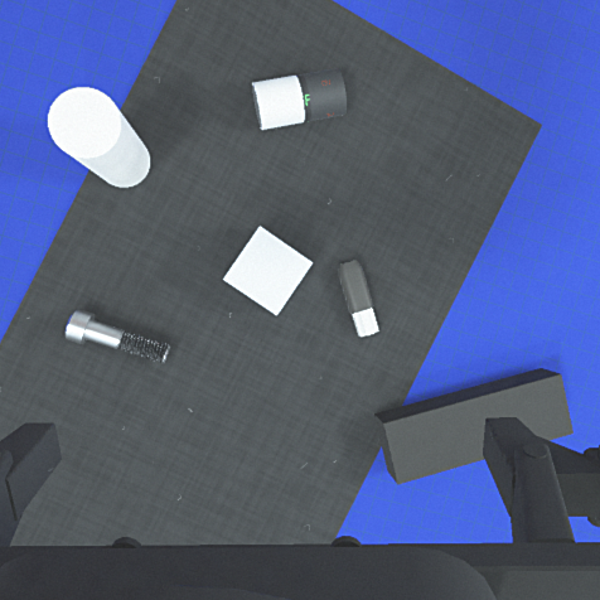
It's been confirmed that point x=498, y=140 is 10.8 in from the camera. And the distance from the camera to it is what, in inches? 10.8 in
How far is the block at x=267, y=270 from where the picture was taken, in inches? ~9.4 in
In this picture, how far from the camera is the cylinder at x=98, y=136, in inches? ~7.6 in
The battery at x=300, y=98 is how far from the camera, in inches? ~9.7 in
